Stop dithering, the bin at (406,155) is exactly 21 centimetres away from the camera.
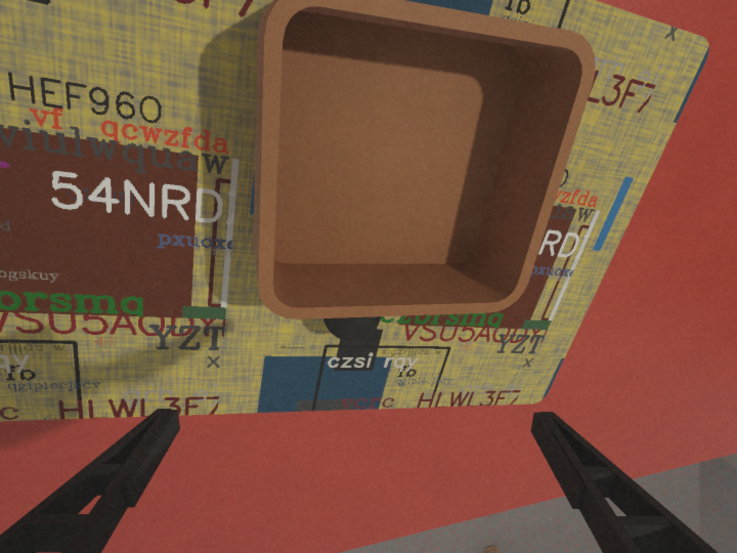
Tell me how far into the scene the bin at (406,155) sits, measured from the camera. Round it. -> 21 centimetres
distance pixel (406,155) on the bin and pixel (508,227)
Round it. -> 6 centimetres
